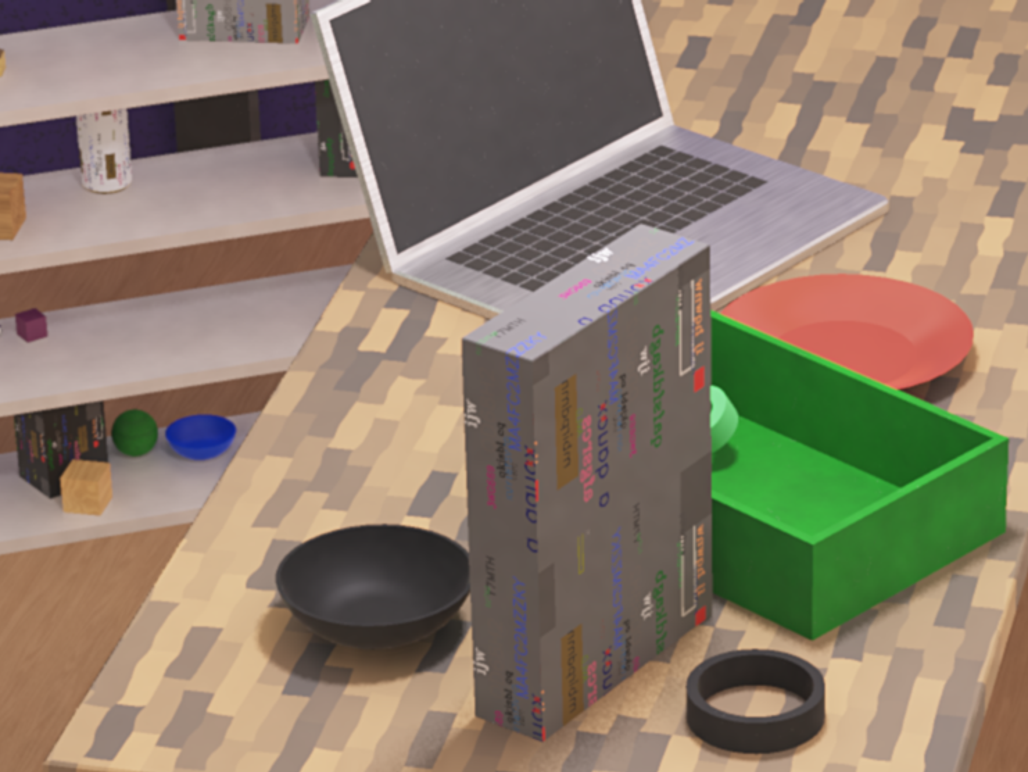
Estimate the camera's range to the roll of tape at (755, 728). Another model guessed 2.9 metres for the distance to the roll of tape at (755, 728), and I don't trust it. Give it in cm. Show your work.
Actual size ~ 9.0 cm
Edges: (686, 701), (824, 701)
Size in the image = 824 - 686 = 138 px
Focal length ~ 4460 px
Depth = focal length * actual size / size in the image = 4460 * 9.0 / 138 = 290.9 cm
